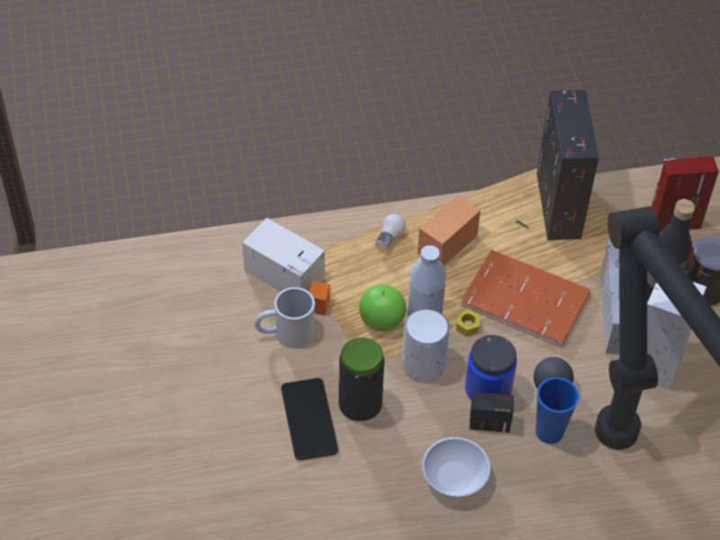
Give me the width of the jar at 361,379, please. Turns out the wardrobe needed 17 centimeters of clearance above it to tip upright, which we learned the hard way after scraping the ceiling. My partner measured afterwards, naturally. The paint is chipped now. Close to 7 centimeters.
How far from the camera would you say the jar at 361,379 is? The depth is 226 centimeters.
